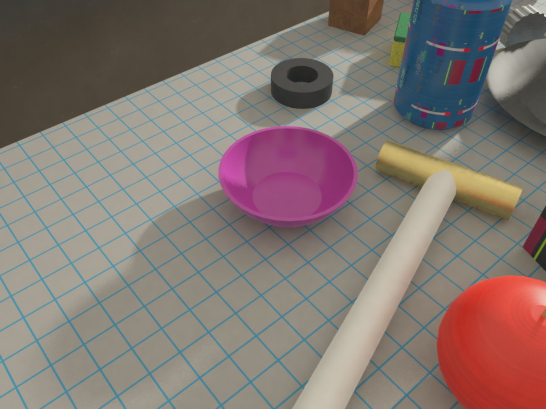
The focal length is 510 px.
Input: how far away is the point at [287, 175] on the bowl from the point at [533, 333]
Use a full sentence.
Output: Between the point at [287, 175] on the bowl and the point at [533, 333], the distance is 0.231 meters.
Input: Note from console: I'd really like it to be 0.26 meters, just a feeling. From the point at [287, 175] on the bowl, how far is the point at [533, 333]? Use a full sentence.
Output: The direct distance between the point at [287, 175] on the bowl and the point at [533, 333] works out to 0.231 meters.
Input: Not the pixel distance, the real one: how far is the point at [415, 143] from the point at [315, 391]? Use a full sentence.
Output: The straight-line distance between the point at [415, 143] and the point at [315, 391] is 0.264 meters.
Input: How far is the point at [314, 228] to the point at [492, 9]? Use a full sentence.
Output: The point at [314, 228] and the point at [492, 9] are 0.215 meters apart.
